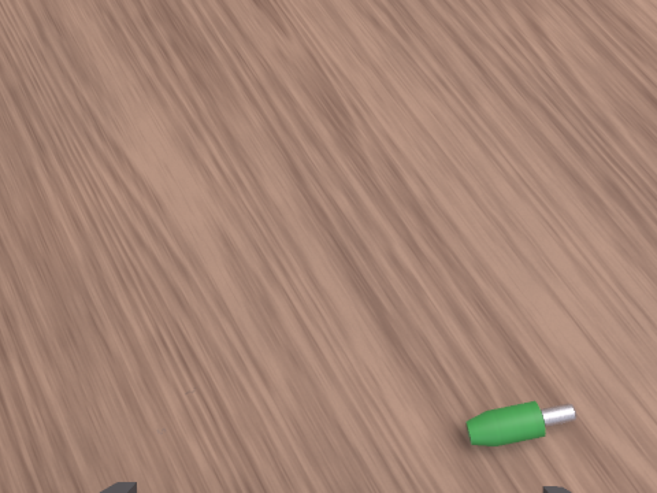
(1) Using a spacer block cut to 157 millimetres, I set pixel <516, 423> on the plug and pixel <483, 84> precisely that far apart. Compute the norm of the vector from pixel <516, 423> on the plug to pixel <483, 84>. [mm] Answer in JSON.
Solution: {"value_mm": 157}
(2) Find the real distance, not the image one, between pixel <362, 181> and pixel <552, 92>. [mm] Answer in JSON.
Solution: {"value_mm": 98}
